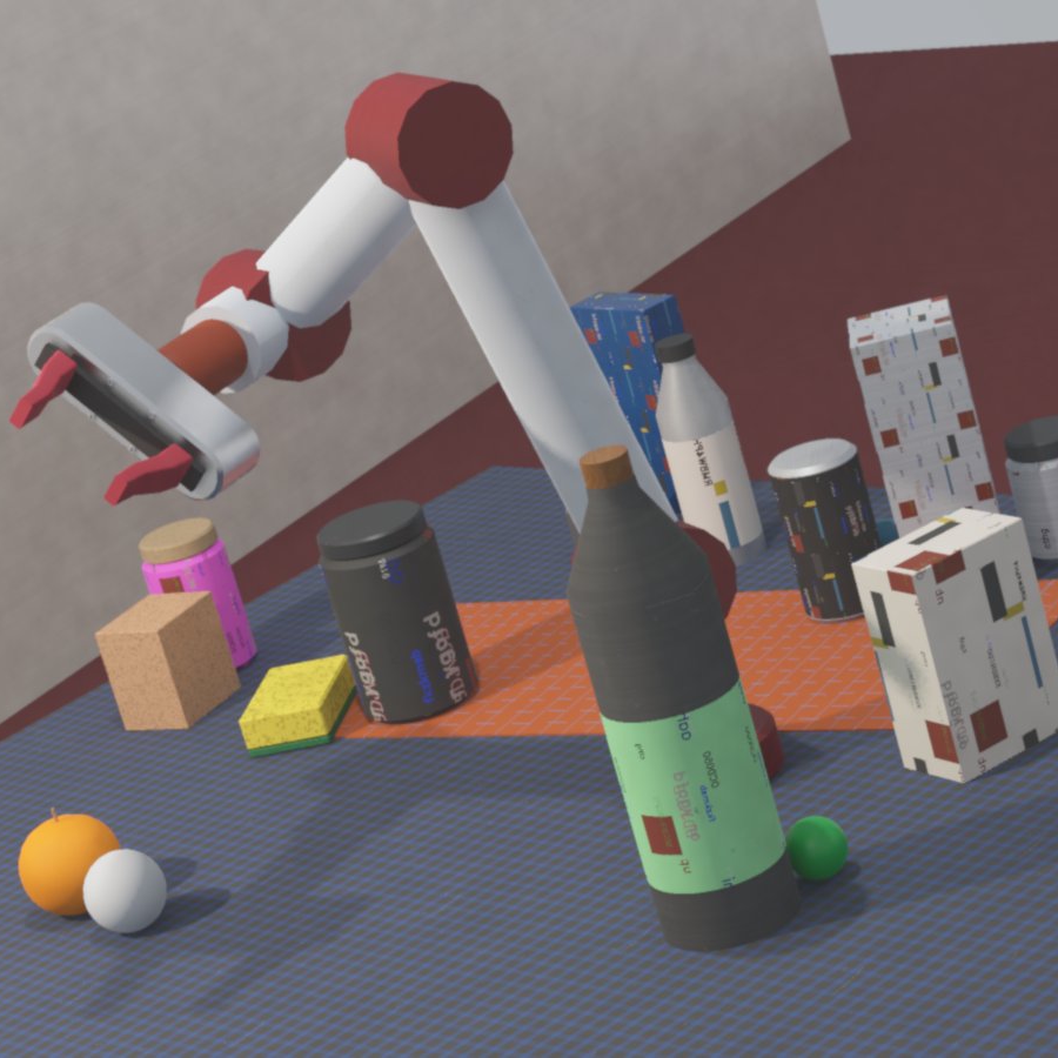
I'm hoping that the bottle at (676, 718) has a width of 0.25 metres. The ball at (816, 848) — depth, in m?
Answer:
Roughly 2.34 metres from the viewpoint.
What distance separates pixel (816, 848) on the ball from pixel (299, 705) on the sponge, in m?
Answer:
About 0.6 metres, straight-line.
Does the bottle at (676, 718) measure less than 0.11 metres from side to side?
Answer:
yes
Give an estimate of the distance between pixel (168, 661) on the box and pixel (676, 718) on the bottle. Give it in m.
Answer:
They're about 0.76 metres apart.
